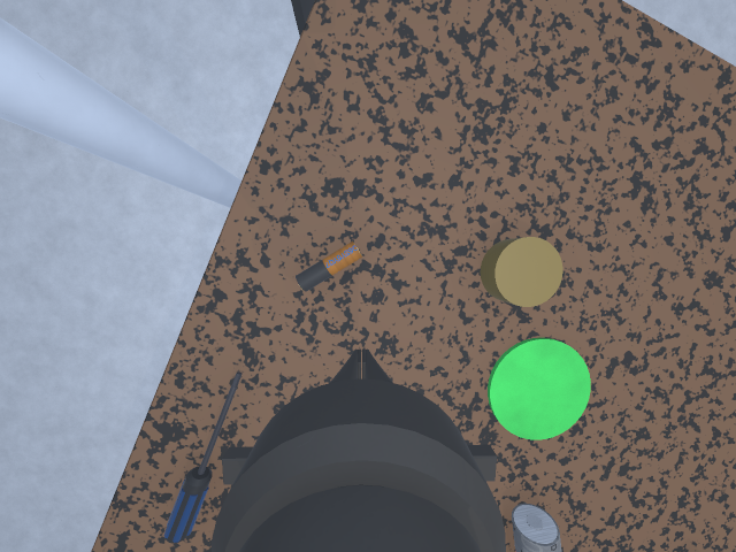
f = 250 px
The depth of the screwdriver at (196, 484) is 7.4in.
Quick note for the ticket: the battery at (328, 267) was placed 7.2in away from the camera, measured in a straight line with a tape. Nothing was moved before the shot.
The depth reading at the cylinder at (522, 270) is 7.2in.
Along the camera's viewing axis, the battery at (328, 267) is 7.2in out.
